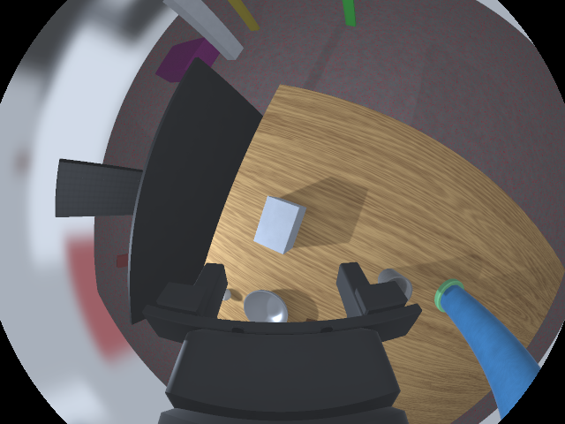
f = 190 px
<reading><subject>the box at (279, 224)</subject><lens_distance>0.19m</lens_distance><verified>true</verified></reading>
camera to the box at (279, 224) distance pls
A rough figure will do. 0.19m
